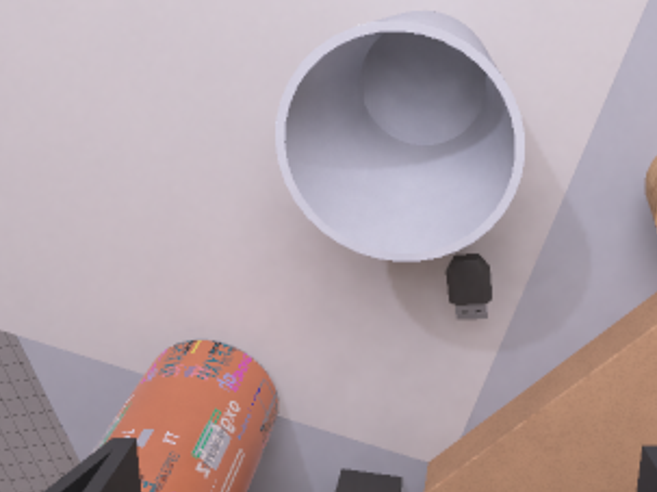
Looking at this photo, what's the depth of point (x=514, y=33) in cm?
32.2
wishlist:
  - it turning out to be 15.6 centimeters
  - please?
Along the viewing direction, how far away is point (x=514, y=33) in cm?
32.2
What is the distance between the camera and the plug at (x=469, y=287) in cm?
36.3
